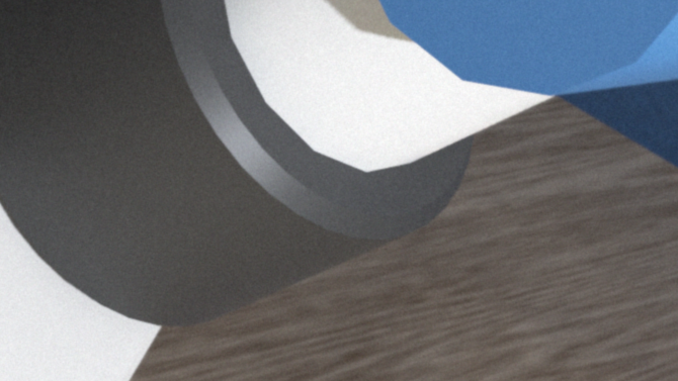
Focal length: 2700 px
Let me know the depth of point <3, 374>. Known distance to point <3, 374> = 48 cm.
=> 48 cm
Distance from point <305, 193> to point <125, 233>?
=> 3.7 cm
